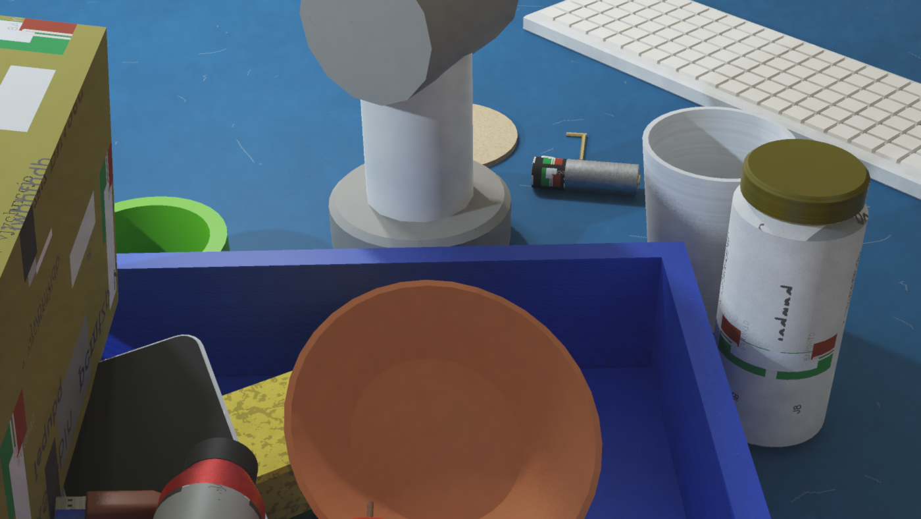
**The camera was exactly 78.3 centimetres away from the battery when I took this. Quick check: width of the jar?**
5.8 centimetres.

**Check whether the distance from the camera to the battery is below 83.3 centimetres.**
Yes.

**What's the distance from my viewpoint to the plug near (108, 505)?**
48.1 centimetres.

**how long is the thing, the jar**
15.2 centimetres.

